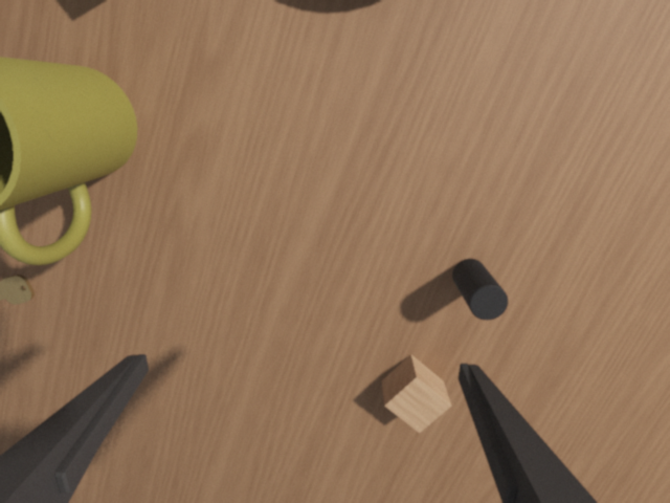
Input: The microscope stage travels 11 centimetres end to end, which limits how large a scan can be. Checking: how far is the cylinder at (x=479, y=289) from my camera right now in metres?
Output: 0.271 m
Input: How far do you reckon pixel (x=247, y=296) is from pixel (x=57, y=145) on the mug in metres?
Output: 0.157 m
